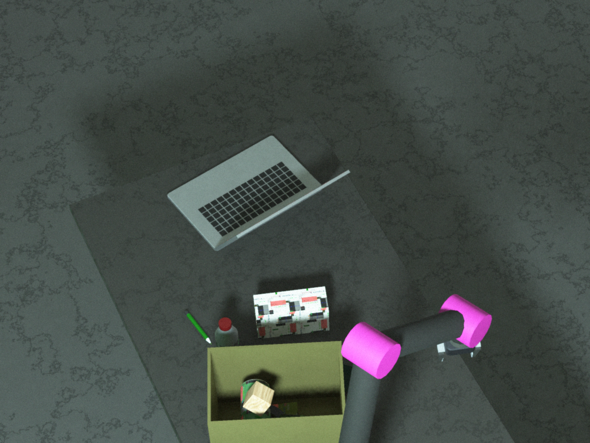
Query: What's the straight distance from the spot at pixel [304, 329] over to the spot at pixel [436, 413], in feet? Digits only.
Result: 1.3
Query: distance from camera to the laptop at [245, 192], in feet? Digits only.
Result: 13.9
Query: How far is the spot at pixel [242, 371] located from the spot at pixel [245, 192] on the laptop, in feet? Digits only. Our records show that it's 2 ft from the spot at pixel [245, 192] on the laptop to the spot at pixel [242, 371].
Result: 2
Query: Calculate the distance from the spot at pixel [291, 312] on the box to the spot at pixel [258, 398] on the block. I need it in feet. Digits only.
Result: 1.1
